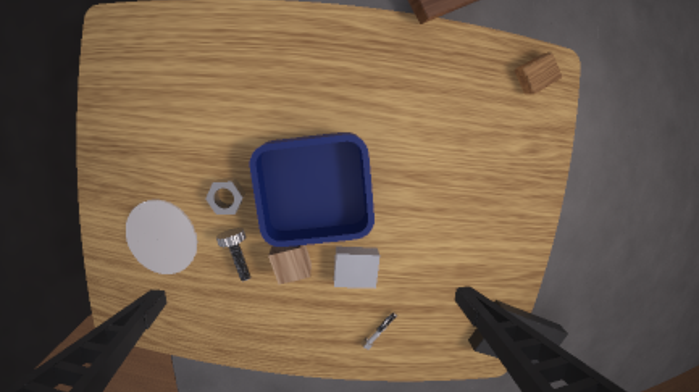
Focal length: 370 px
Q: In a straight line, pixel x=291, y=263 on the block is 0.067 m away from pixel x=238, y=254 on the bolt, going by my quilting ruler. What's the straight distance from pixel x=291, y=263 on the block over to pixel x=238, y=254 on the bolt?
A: 0.067 m
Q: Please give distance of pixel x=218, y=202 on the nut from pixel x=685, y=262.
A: 0.843 m
